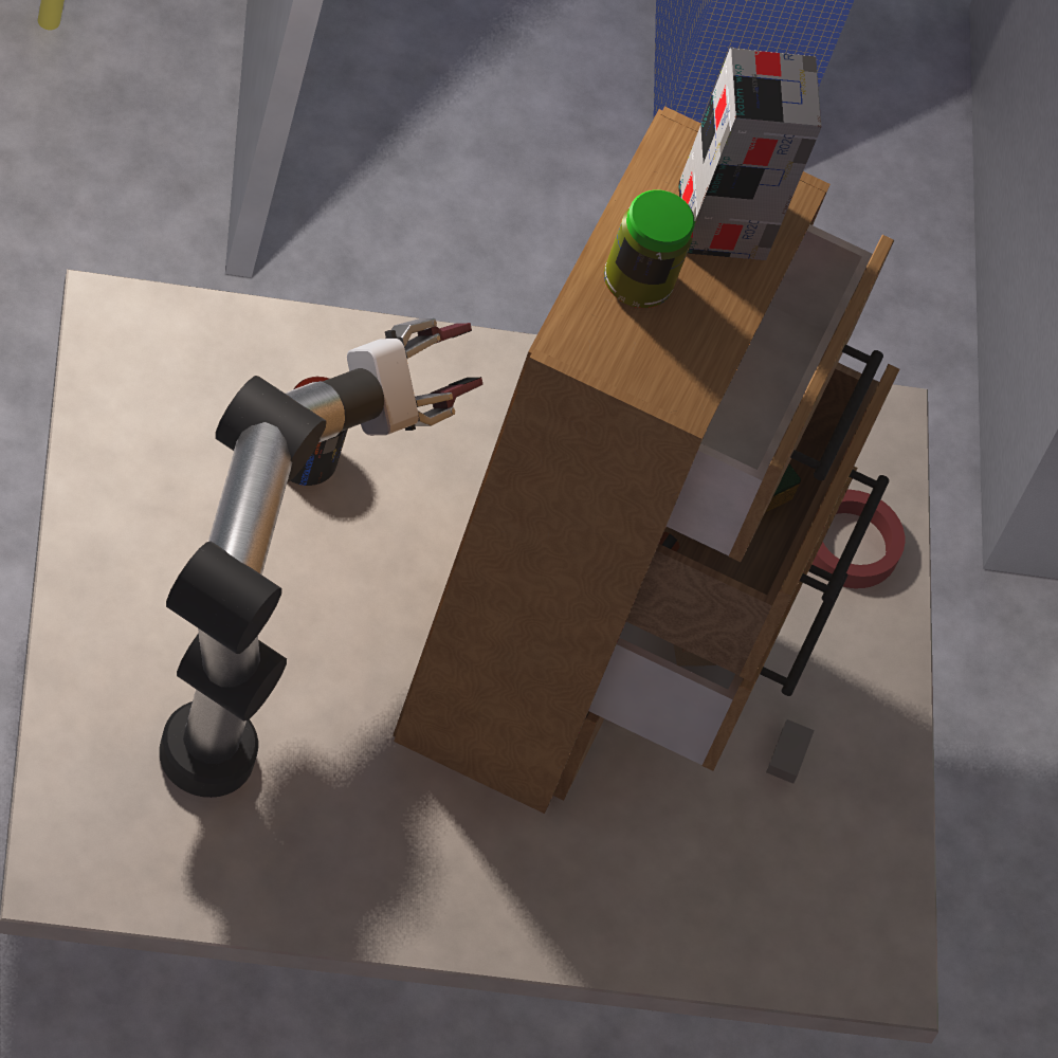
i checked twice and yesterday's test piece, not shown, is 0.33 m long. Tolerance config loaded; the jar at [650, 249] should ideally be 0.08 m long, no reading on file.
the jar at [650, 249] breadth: 0.06 m
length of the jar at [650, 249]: 0.11 m
